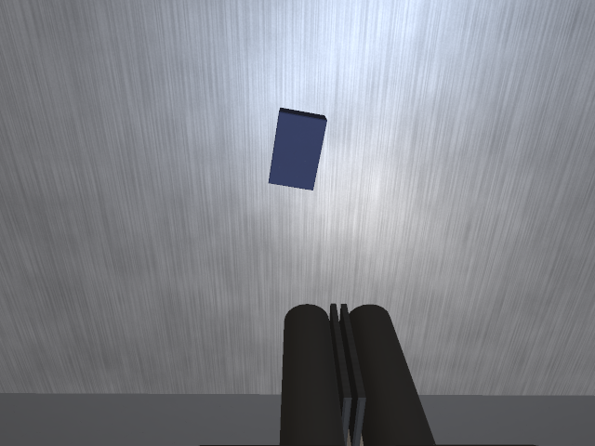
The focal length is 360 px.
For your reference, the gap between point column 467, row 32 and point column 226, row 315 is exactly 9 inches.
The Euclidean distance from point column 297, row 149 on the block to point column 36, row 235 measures 7.1 inches.
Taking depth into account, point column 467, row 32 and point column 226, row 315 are 9 inches apart.
